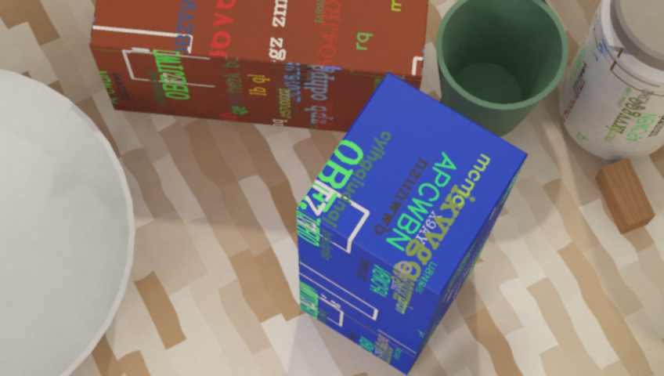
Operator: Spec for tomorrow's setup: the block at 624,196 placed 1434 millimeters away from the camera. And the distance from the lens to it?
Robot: 742 millimeters.
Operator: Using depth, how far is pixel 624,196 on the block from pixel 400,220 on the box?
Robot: 232 millimeters.
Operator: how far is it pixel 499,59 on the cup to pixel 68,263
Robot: 267 millimeters.
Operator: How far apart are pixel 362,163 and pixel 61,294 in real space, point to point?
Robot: 245 millimeters.
